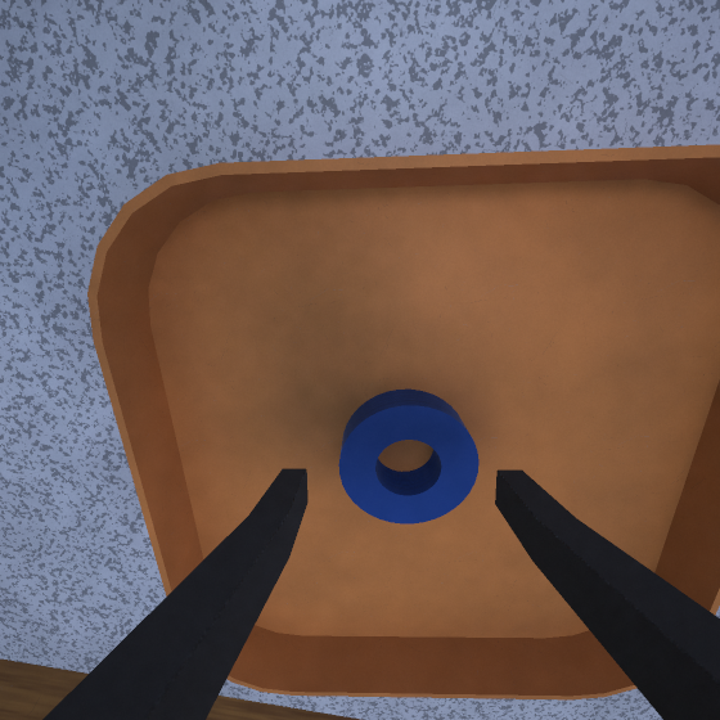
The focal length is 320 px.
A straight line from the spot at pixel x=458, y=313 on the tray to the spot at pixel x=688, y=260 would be 102 millimeters long.
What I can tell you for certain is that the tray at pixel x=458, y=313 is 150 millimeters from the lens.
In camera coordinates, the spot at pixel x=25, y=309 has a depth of 158 millimeters.
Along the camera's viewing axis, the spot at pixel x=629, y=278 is 143 millimeters out.
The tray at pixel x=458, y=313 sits 150 millimeters from the camera.
